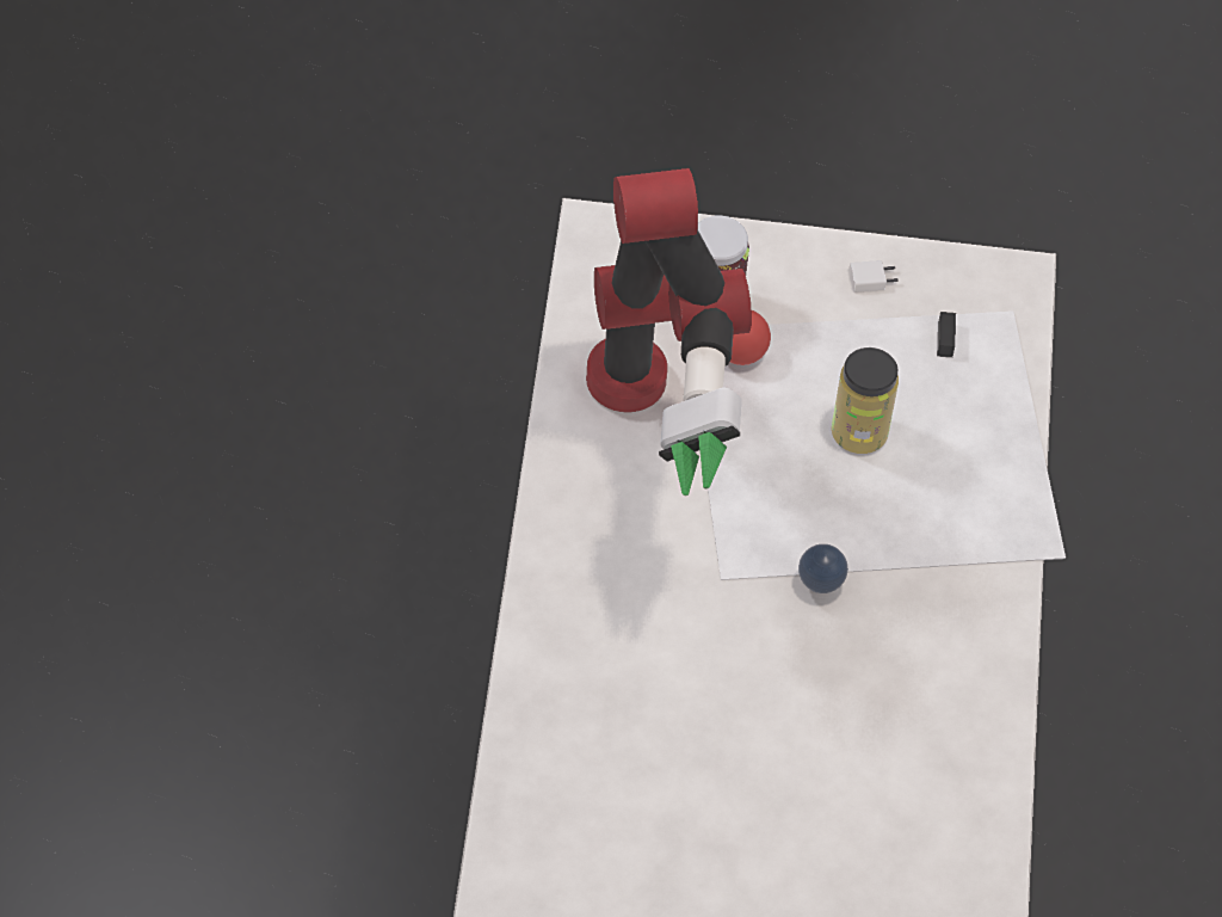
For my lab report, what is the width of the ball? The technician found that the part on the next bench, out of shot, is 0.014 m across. Approx. 0.06 m.
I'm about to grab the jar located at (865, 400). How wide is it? Approx. 0.06 m.
